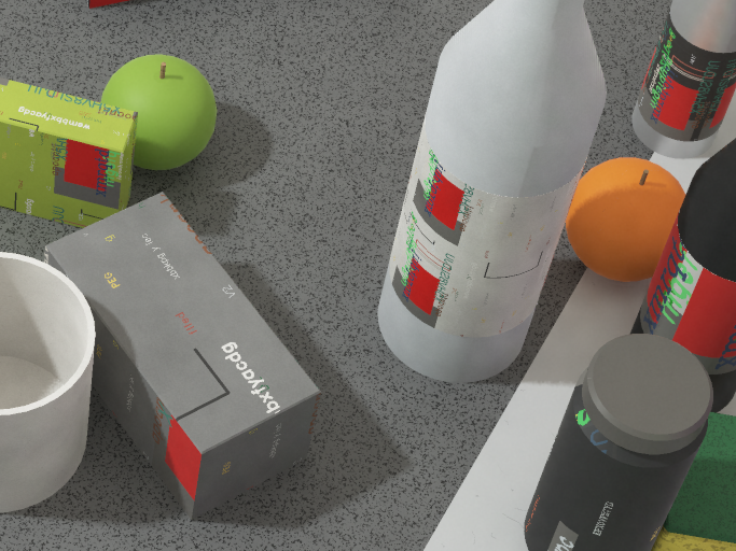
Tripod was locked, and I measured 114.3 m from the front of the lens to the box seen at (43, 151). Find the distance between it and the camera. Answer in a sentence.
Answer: It looks closer to 114.3 cm, so I'd double-check that 114.3 m.
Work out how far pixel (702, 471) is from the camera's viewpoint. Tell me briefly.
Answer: Somewhere near 110.8 cm.
